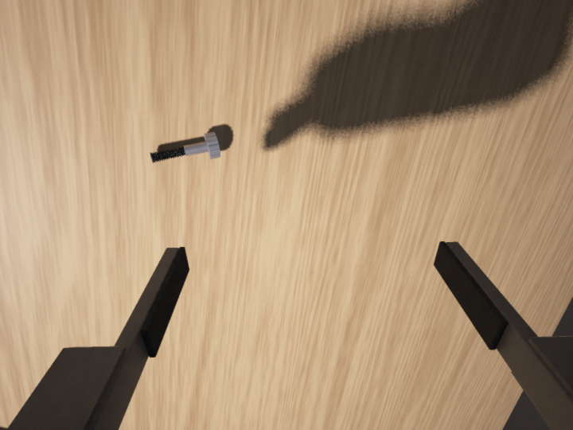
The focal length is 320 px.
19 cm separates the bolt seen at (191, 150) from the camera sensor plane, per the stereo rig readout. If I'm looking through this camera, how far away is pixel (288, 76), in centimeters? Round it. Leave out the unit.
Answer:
21
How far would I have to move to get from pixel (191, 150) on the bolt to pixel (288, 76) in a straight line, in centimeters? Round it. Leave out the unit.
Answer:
8
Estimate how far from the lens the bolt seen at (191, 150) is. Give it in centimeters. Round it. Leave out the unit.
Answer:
19
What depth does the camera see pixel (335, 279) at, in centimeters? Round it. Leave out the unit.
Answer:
29
